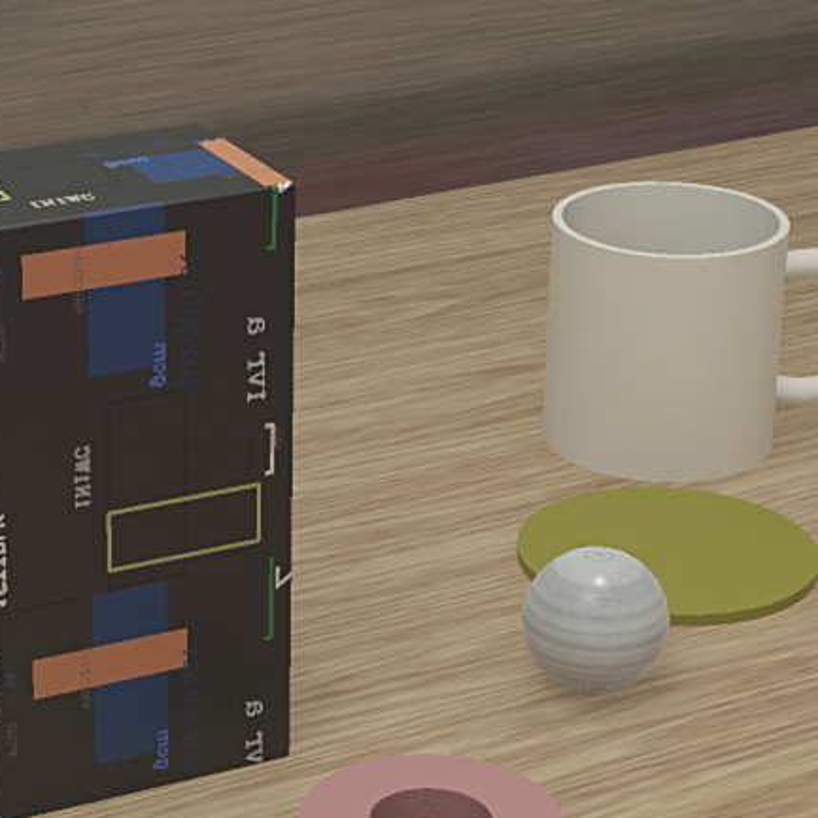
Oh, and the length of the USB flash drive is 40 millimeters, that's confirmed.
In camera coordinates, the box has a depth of 784 millimeters.
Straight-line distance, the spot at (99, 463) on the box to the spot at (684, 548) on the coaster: 257 millimeters.
